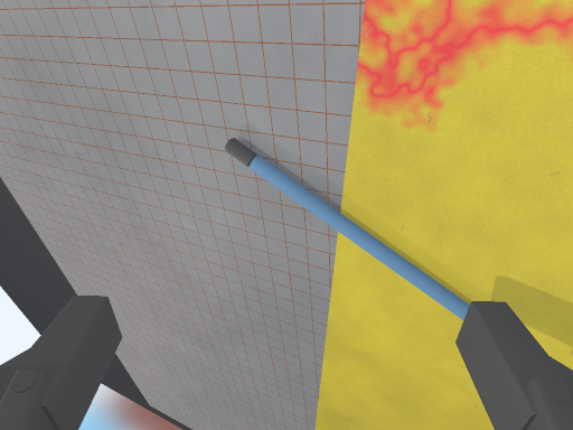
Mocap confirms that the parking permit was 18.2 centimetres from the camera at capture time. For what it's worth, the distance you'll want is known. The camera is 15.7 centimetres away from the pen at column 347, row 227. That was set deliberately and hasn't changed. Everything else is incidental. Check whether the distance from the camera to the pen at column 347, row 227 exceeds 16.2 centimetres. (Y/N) N
